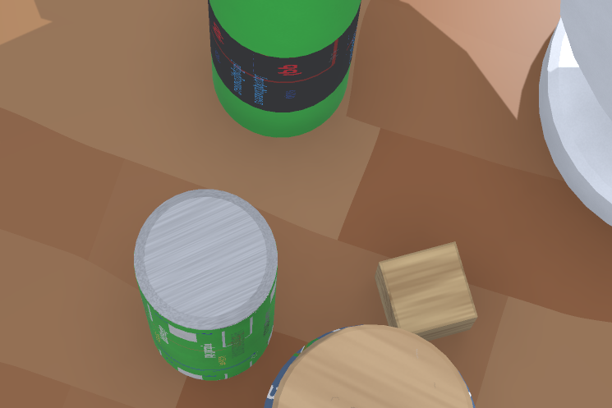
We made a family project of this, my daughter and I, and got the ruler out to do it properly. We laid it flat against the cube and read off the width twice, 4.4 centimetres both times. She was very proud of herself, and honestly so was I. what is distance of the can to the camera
About 90.7 centimetres.
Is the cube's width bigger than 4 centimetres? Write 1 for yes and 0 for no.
1
